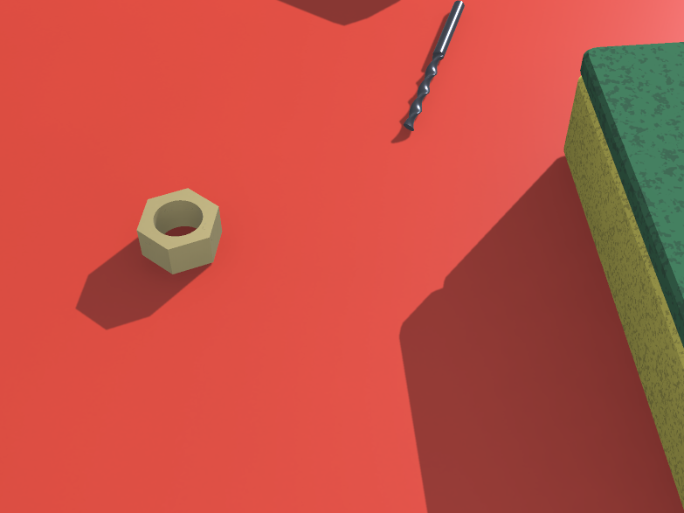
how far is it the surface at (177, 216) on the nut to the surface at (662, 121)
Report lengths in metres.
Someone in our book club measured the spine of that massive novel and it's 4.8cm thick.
A string stretched from the surface at (177, 216) on the nut to the surface at (662, 121) would measure 0.107 meters.
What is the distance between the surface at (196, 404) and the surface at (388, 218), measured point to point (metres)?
The segment joining the surface at (196, 404) and the surface at (388, 218) has a length of 0.064 meters.
